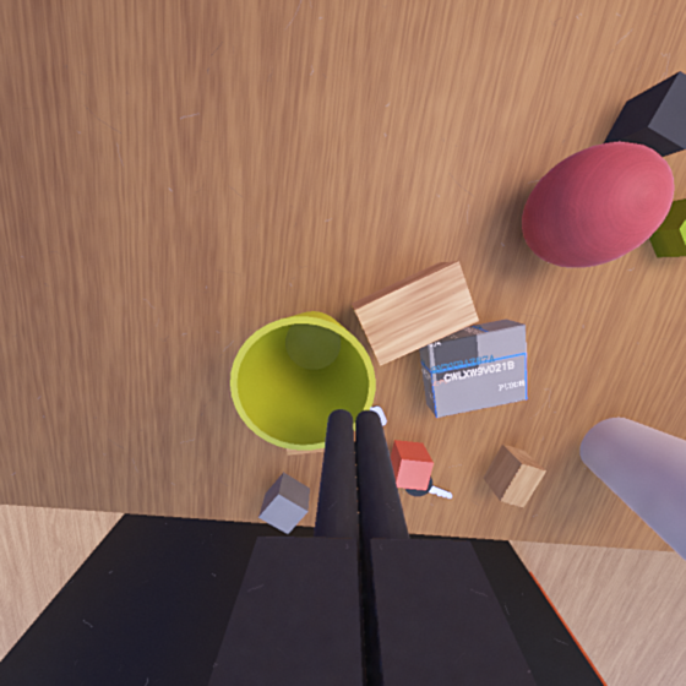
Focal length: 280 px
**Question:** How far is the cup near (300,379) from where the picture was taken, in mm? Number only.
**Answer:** 198

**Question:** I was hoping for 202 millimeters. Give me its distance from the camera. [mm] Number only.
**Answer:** 198

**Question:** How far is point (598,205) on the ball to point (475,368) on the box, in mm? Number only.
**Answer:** 111

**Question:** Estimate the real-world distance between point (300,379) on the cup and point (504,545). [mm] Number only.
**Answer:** 765

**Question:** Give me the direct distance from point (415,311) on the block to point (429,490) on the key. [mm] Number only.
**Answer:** 172

